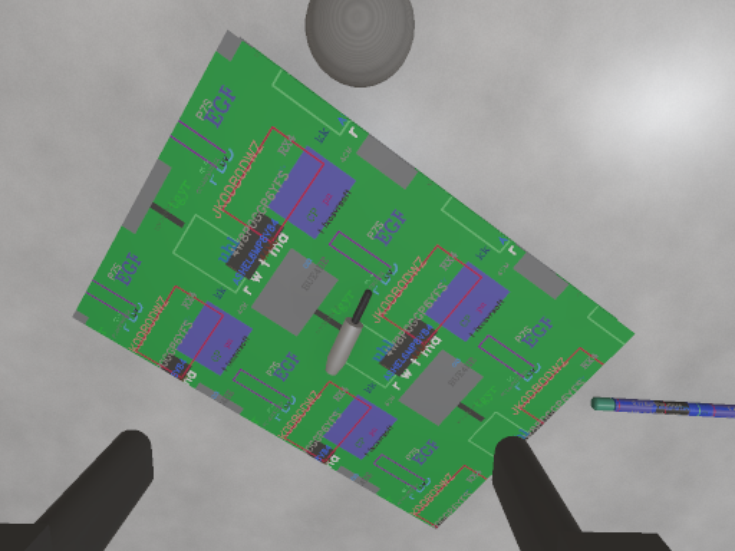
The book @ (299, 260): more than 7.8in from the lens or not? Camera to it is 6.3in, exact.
No

